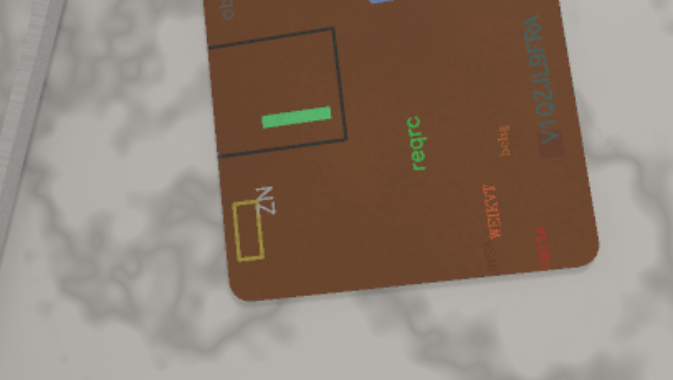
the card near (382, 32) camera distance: 5.4 inches
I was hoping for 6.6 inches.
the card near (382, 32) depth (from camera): 5.4 inches
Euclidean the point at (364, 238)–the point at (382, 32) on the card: 1.3 inches
